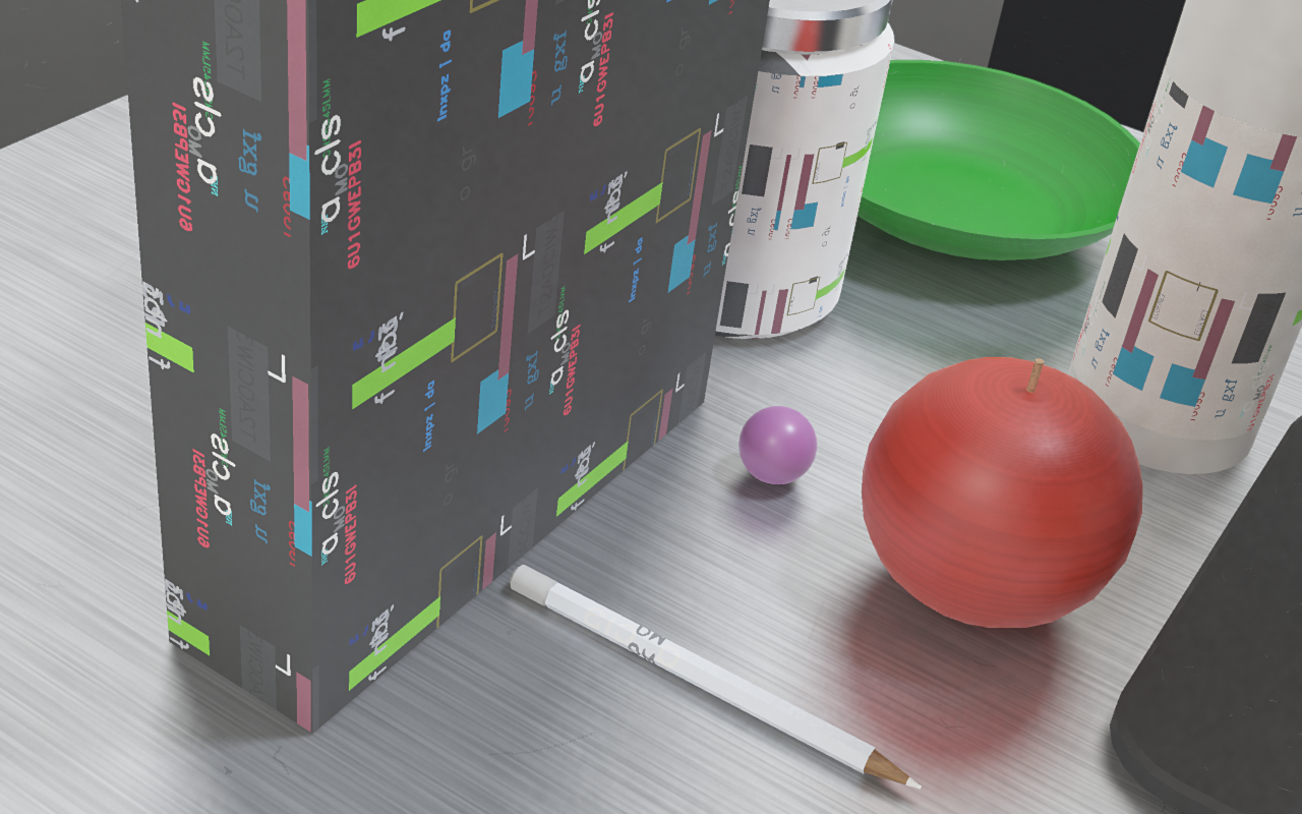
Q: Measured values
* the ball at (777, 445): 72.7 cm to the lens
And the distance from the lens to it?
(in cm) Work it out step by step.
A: Depth ≈ 72.7 cm (given)
So the depth is 72.7 cm.
